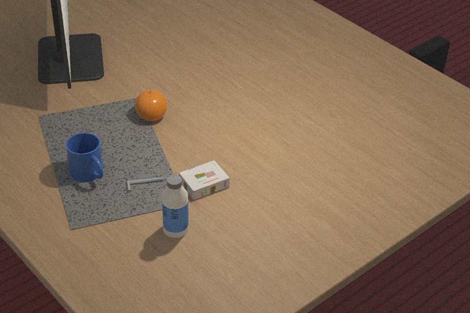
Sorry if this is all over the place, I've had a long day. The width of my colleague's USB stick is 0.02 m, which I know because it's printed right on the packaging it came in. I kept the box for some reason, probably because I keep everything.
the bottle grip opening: 0.05 m
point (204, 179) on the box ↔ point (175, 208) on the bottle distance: 0.17 m
